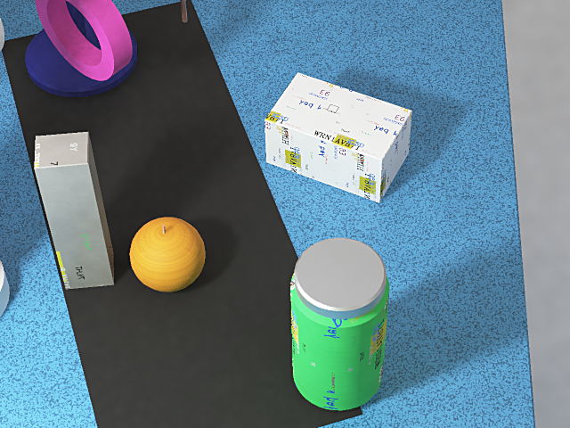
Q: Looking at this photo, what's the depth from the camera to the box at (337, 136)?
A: 1220 mm
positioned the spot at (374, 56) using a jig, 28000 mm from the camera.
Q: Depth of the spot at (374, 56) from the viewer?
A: I think there's been a mix-up: it looks like 1387 mm, not 28000 mm.
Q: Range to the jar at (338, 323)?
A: 990 mm
